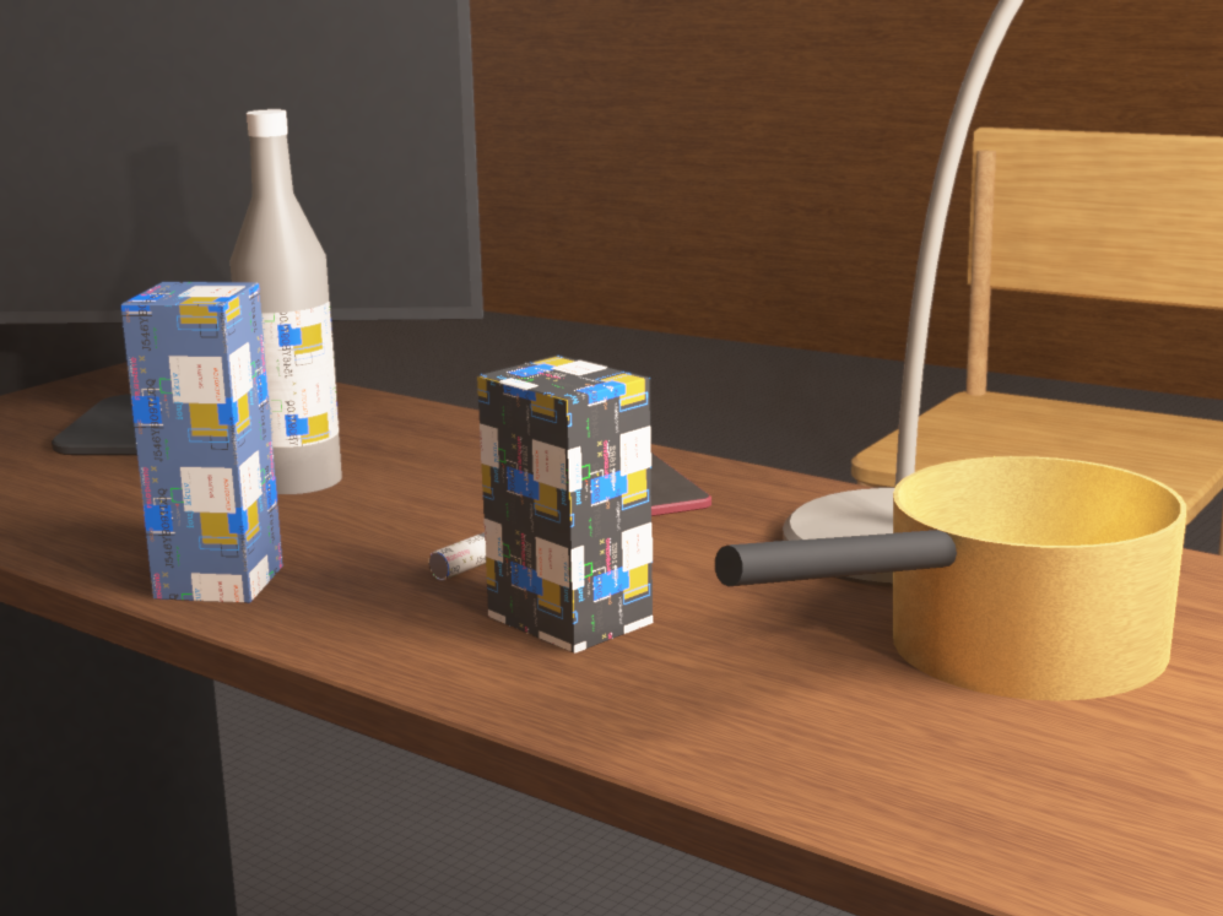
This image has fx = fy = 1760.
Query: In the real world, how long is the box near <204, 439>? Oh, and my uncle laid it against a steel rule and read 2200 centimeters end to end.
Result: 2200 centimeters can't be right. It looks like about 21.8 centimeters.
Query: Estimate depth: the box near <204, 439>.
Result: Approximately 117.1 centimeters
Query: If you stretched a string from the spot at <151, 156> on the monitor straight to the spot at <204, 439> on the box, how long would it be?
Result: Approximately 46.4 centimeters
